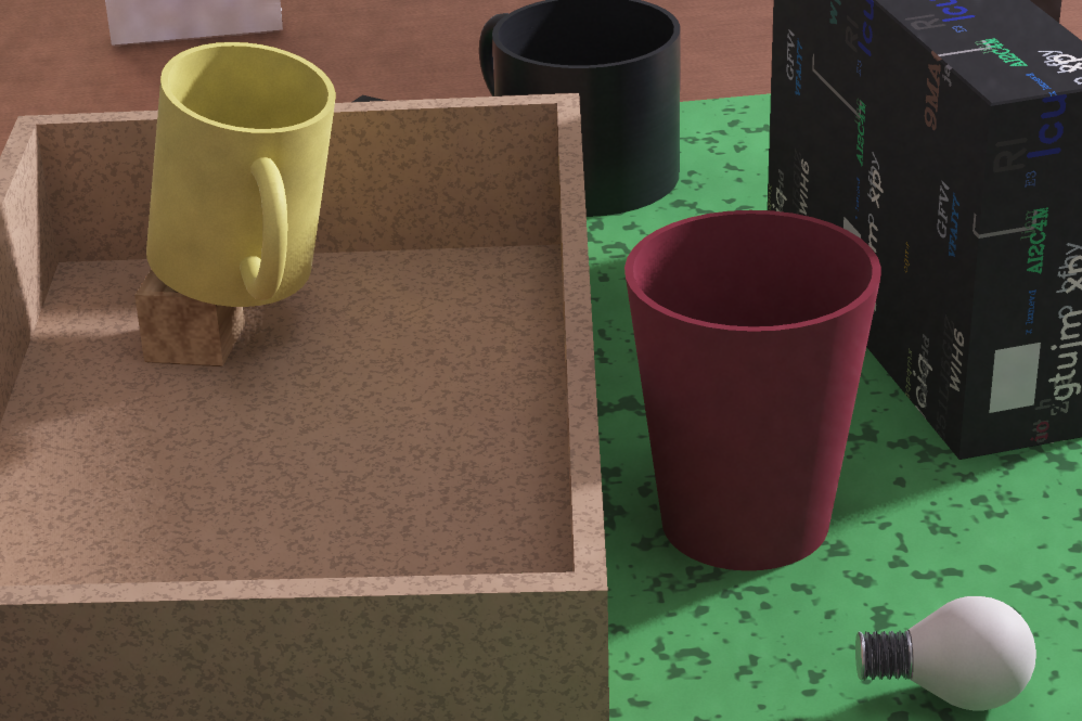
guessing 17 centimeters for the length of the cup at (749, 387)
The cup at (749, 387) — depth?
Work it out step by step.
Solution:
Actual size ≈ 13.3 cm
Edges: (693, 559), (765, 210)
Size in pixels = √((765 − 693)² + (559 − 210)²) = 356 px
Focal length ≈ 2230 px
Distance = focal length × actual size ÷ size in pixels = 2230 × 13.3 ÷ 356 = 83.3 cm
